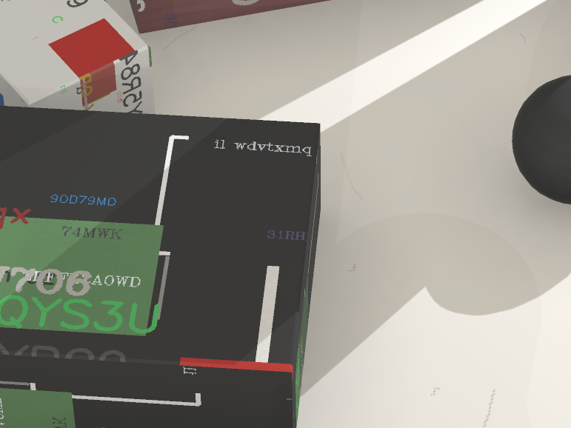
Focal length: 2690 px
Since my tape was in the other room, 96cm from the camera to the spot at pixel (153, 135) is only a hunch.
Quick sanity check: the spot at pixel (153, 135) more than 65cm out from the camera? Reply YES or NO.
YES

